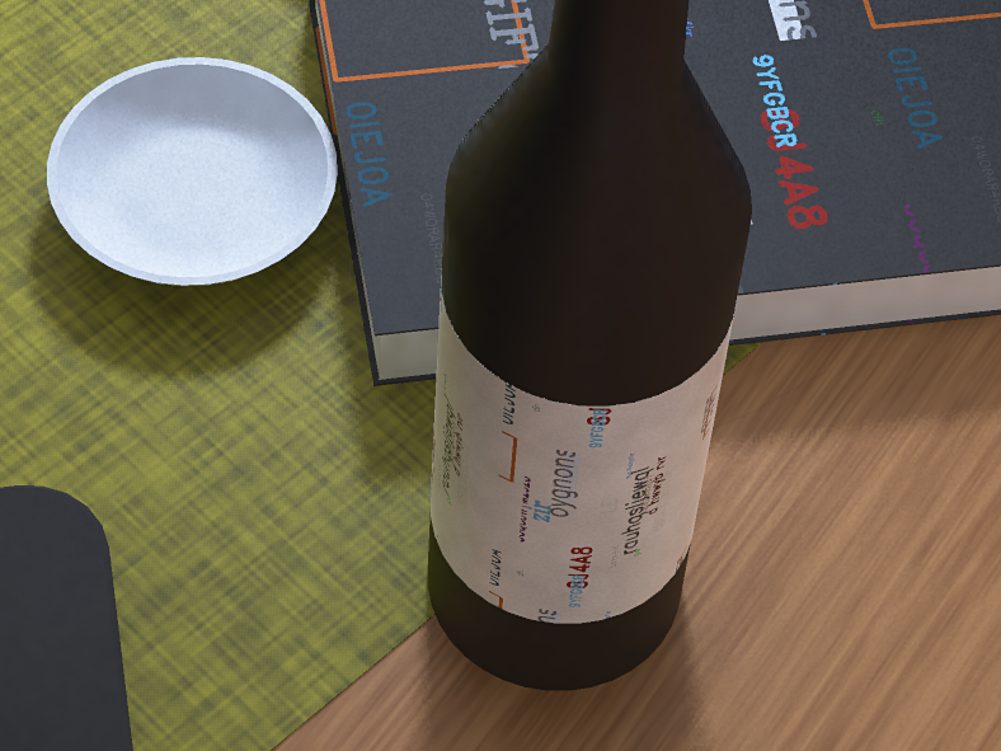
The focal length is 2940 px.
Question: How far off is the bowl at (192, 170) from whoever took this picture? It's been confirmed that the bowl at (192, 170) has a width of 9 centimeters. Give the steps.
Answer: Real span = 9.0 cm, as given
Edge pixels: (47, 171), (337, 171)
Span in the image = 337 − 47 = 290 px
Depth = focal length × real span ÷ span in the image = 2940 × 9.0 ÷ 290 = 91.2 cm
